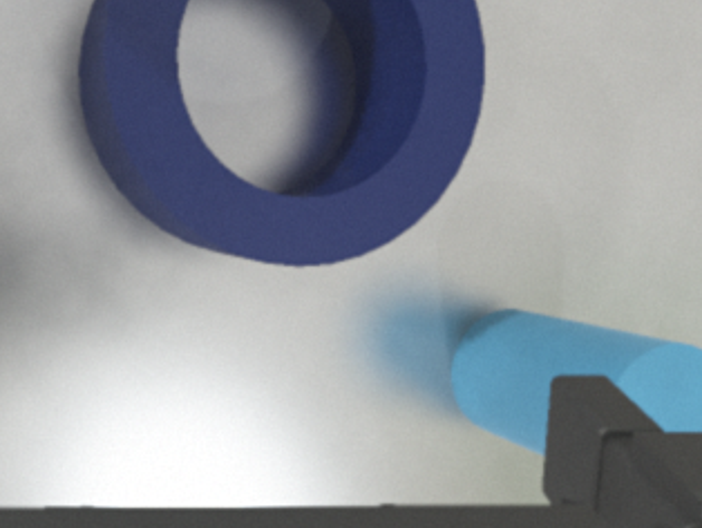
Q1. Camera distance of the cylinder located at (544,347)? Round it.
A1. About 0.31 m.

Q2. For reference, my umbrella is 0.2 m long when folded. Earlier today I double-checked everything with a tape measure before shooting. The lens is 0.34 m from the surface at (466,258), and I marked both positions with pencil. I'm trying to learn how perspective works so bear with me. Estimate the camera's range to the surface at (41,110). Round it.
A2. About 0.27 m.

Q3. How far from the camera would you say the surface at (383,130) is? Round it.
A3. About 0.29 m.

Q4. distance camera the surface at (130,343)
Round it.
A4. About 0.29 m.

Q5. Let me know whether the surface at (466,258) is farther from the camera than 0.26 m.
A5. Yep.

